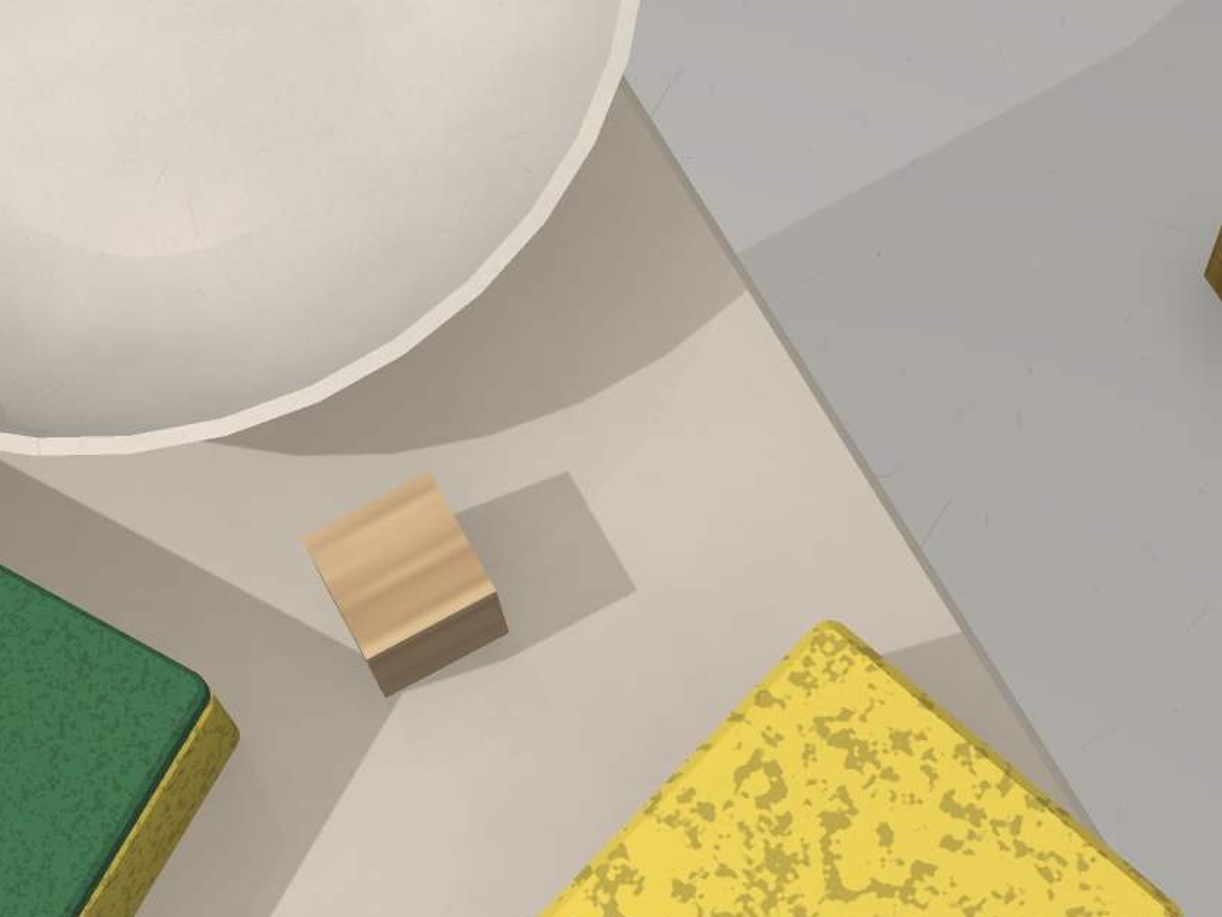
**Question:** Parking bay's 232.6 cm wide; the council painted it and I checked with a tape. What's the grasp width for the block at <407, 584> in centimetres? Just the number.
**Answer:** 2.3

